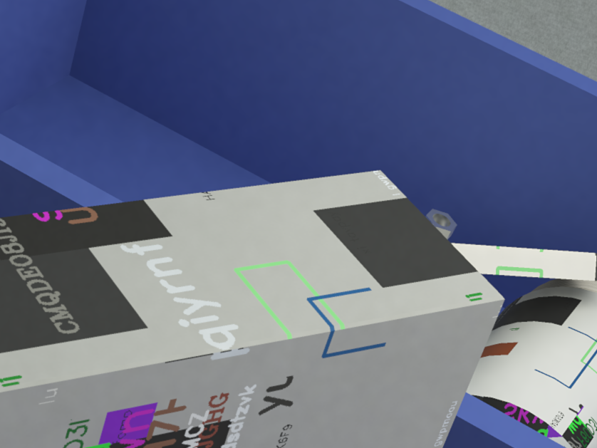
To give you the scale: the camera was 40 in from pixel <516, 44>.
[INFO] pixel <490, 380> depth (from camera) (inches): 32.9
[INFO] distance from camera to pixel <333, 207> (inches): 24.3
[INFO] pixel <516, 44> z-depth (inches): 40
